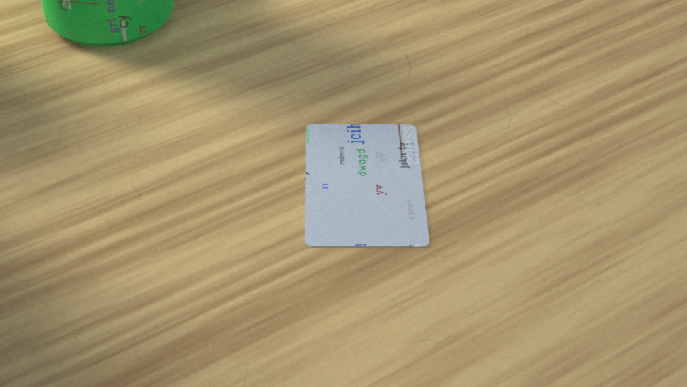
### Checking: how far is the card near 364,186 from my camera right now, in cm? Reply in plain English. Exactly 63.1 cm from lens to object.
63.1 cm.

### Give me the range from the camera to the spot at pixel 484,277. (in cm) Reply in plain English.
The depth is 58 cm.

